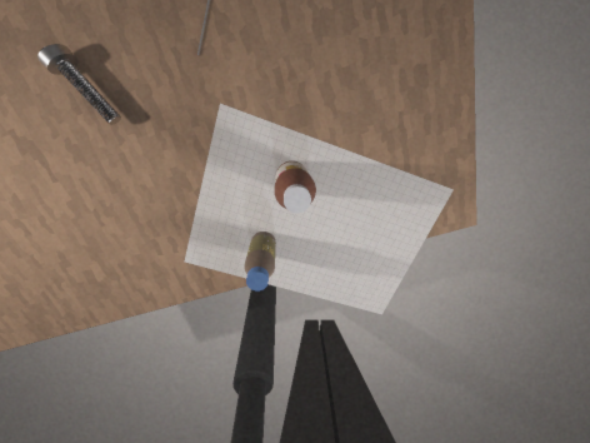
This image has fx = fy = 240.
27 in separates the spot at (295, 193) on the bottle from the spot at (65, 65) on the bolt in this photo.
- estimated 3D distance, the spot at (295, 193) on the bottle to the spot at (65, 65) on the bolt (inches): 27
